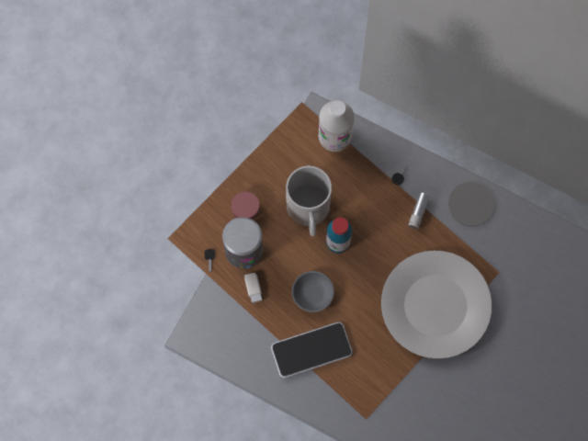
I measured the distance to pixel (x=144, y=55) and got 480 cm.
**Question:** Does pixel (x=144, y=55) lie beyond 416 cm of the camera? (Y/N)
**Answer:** Y

